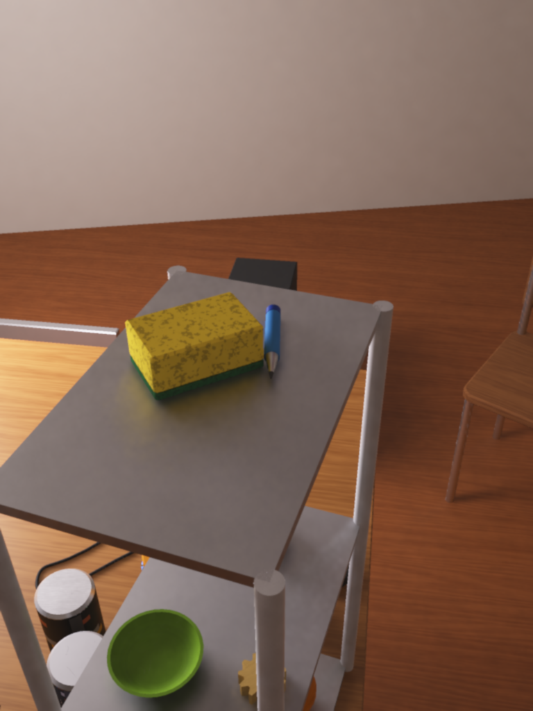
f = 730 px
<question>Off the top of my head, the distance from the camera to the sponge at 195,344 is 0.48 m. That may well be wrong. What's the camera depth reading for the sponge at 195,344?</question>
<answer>around 0.509 m</answer>
